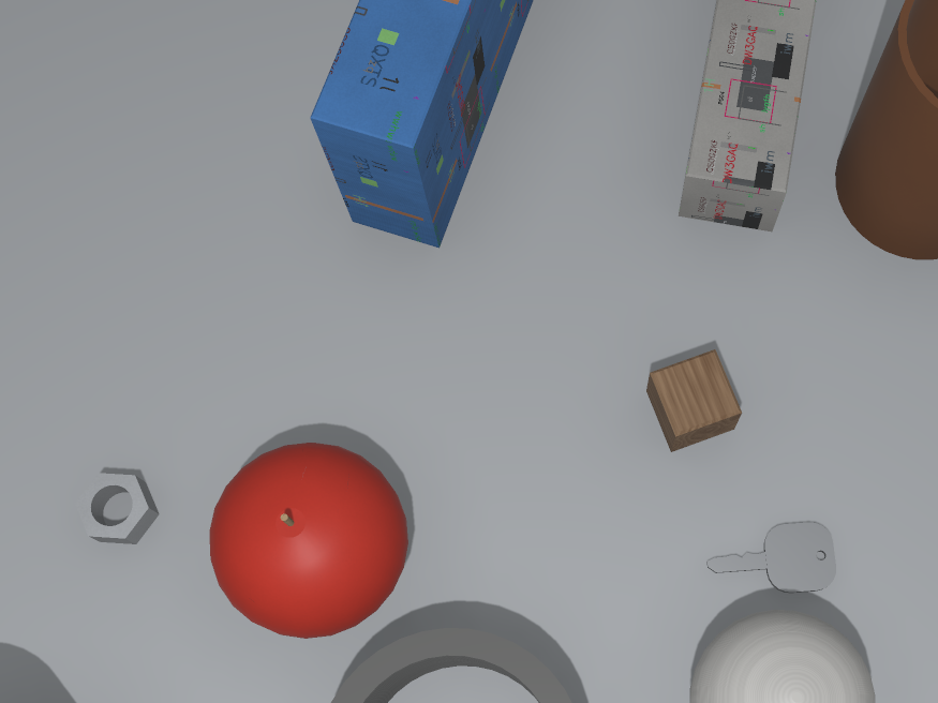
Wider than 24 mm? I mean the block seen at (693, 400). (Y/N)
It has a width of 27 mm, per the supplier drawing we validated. Y
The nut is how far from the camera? about 446 mm
